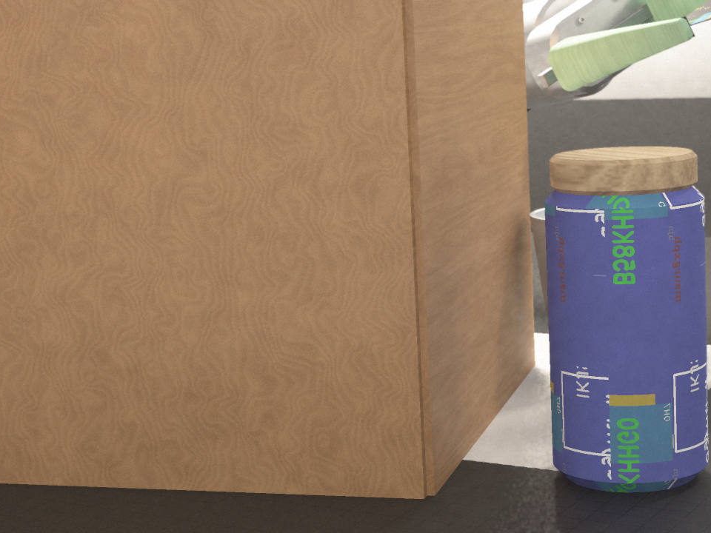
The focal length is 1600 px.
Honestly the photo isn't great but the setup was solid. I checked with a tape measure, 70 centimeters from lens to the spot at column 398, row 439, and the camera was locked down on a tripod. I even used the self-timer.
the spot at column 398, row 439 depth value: 70 centimeters
